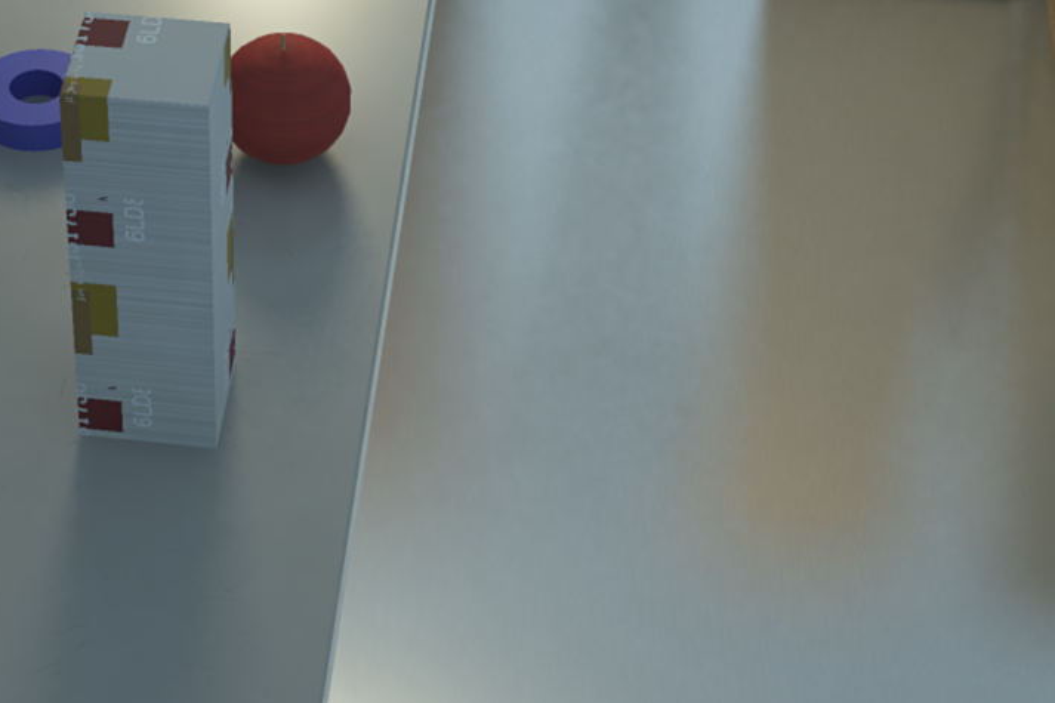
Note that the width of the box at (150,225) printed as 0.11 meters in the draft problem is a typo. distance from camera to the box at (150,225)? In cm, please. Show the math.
Physical size ≈ 8.5 cm
Edge pixels: (67, 231), (233, 228)
Apparent size = √((233 − 67)² + (231 − 228)²) = 166 px
Focal length ≈ 3000 px
Distance from the camera = focal length × physical size / apparent size = 3000 × 8.5 / 166 = 153.6 cm
